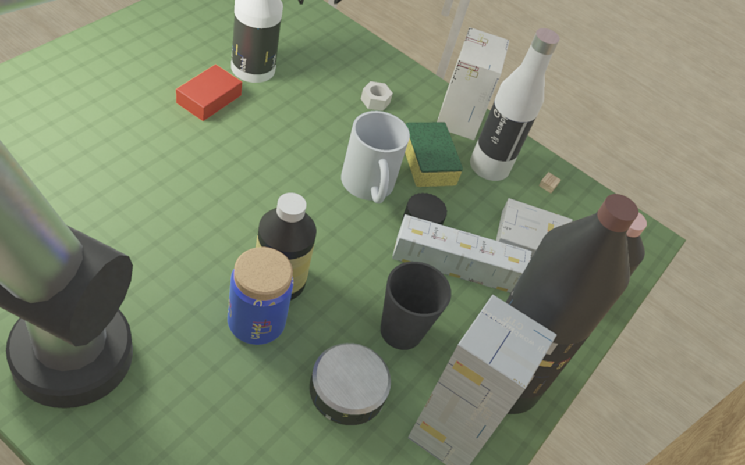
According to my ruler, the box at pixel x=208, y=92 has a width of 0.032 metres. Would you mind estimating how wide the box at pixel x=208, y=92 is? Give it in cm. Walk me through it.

Real span = 3.2 cm, as given
So the width is 3.2 cm.
